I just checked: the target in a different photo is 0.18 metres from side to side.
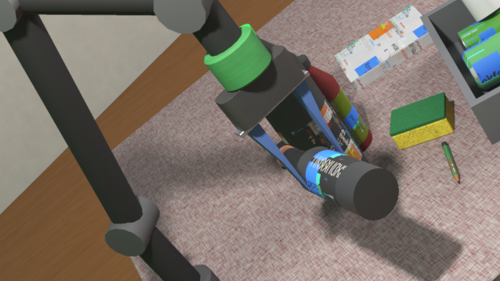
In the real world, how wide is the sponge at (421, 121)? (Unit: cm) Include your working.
Distance ≈ 123.3 cm
Edges: (415, 102), (428, 140)
Size in the image = √((428 − 415)² + (140 − 102)²) = 40 px
Focal length ≈ 810 px
True size = distance × size in the image ÷ focal length = 123.3 × 40 ÷ 810 = 6.1 cm
